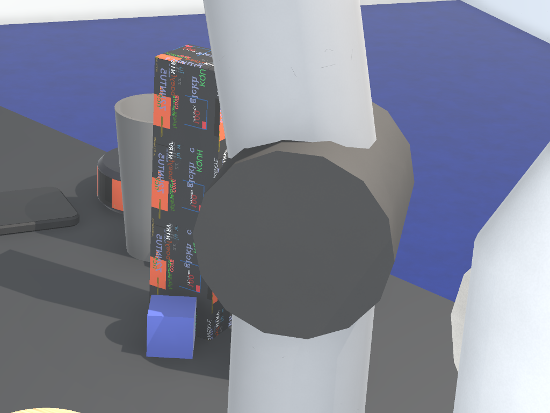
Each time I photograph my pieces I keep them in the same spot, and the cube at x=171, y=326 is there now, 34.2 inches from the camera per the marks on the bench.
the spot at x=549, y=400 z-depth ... 18.5 inches.
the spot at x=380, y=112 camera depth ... 26.3 inches.
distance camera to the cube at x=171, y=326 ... 34.2 inches.
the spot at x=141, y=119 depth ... 40 inches.
